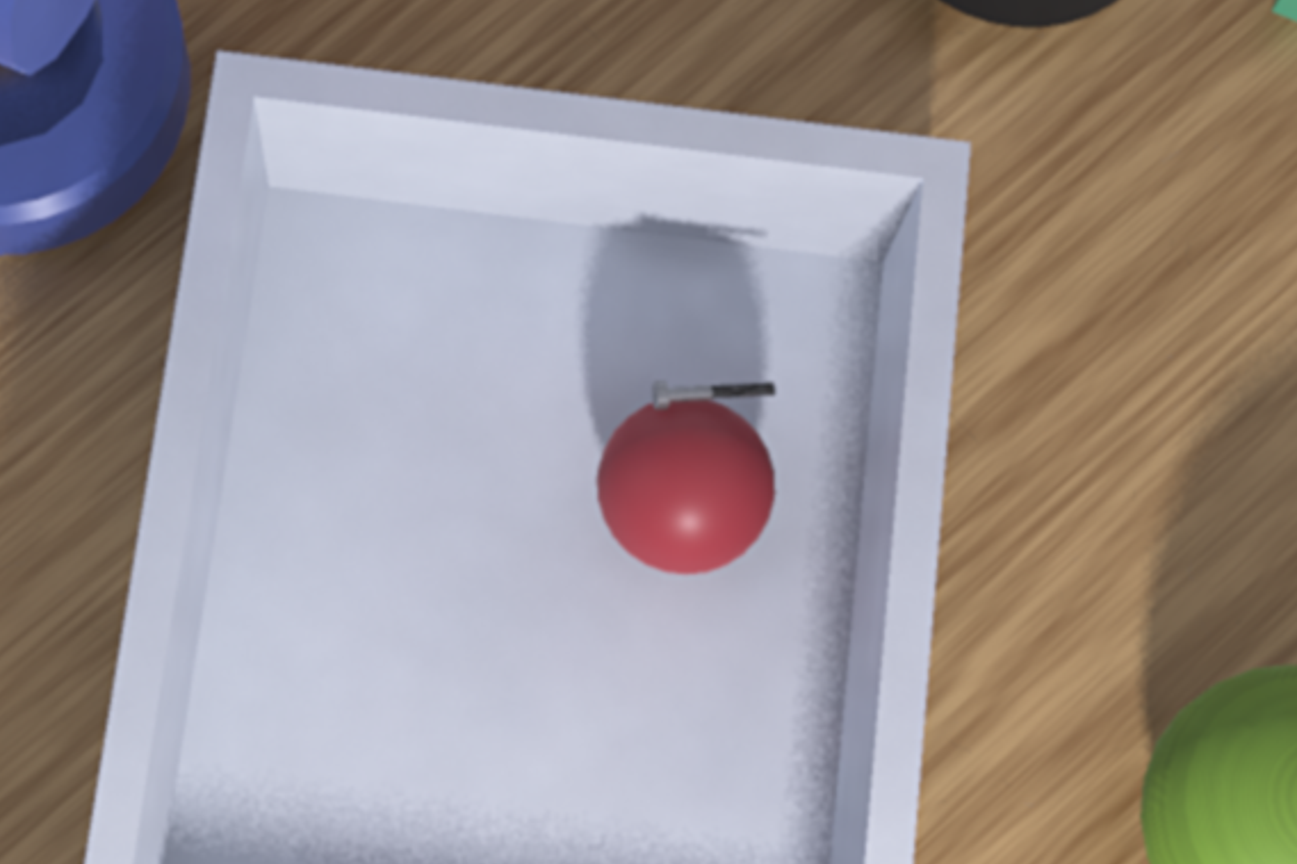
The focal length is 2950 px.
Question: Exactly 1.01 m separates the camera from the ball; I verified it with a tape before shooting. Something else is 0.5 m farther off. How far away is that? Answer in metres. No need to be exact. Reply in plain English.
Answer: Going by the figure you gave, it's 1.51 m.

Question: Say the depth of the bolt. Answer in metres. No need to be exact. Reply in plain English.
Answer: The bolt is at a depth of 1.03 m.

